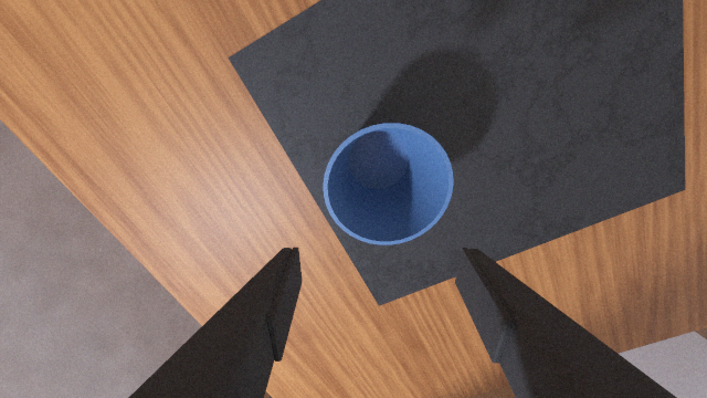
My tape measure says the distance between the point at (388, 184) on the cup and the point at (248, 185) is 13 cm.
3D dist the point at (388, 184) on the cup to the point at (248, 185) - 13 cm
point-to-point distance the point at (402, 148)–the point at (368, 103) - 4.7 cm
